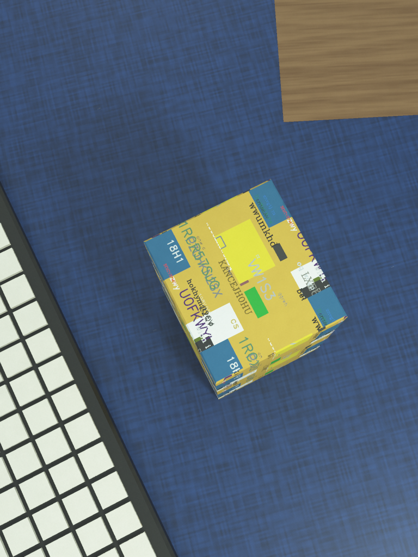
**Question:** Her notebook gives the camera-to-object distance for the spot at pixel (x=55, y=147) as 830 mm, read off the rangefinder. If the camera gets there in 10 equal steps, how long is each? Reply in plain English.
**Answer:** It works out to 83 mm.

